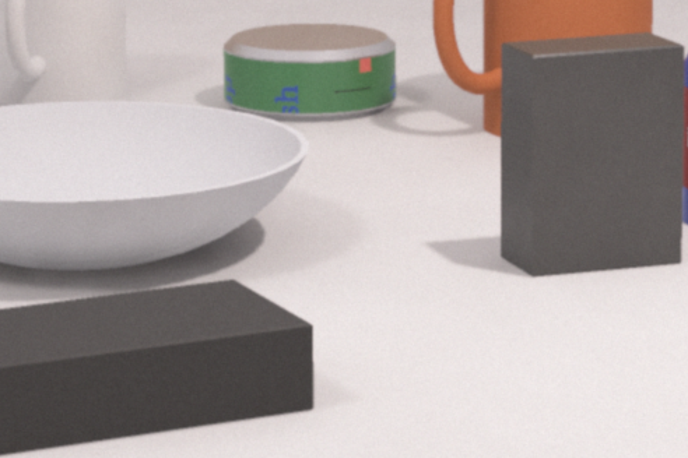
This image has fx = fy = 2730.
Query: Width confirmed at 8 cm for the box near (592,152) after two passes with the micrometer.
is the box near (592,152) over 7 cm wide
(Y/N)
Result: Y
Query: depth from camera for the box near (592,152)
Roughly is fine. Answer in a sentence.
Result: It's 121 cm away.
